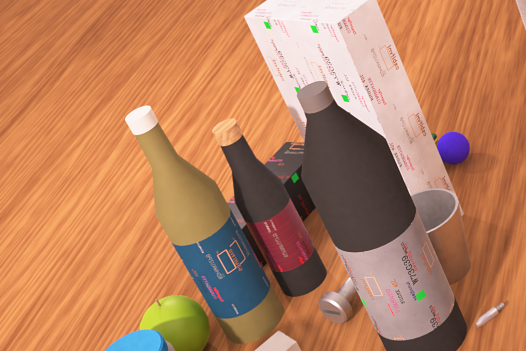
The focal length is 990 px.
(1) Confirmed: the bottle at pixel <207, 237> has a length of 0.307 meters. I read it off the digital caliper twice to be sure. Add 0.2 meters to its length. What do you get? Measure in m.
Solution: 0.507 meters
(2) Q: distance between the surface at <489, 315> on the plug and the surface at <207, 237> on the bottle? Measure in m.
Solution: 0.314 meters
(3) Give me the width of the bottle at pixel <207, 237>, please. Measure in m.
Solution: 0.075 meters
